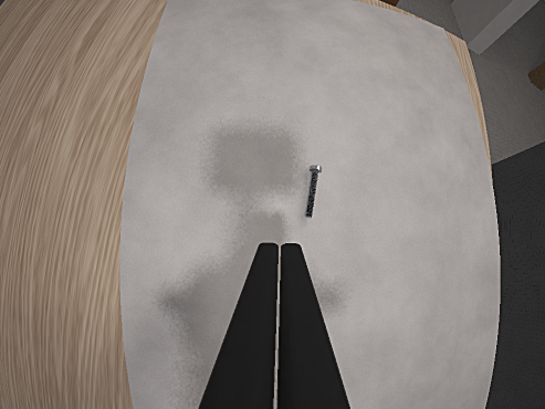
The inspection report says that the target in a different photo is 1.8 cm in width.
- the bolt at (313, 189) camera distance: 16.3 cm
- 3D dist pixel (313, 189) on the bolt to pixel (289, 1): 17.9 cm
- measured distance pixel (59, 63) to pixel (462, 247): 36.9 cm
